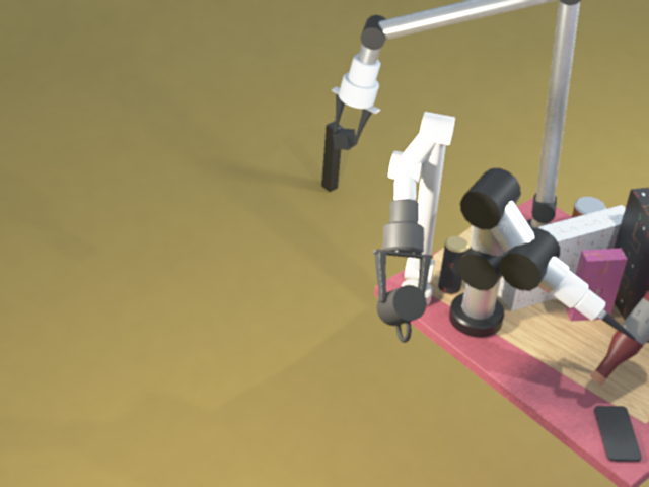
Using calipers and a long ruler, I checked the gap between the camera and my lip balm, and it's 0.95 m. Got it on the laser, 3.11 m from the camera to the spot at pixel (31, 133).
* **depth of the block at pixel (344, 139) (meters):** 2.08
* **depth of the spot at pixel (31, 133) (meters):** 3.11
